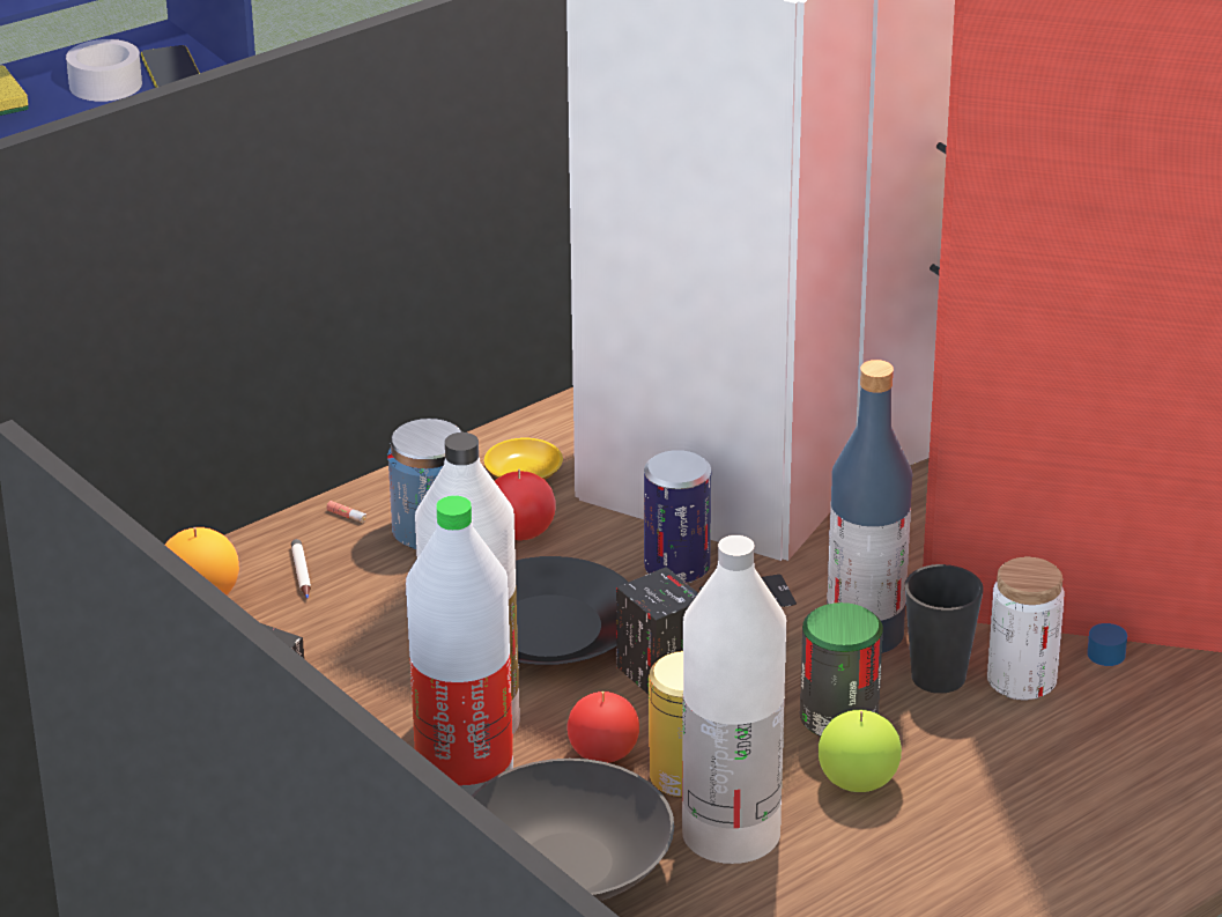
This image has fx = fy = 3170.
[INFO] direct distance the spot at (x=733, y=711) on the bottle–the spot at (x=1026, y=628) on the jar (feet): 1.2
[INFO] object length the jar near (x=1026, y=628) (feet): 0.4
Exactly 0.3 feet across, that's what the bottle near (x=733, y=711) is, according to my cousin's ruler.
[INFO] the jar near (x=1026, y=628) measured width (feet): 0.2
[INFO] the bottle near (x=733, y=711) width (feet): 0.3
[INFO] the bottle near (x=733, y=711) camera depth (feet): 9.5
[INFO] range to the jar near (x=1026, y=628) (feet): 10.4
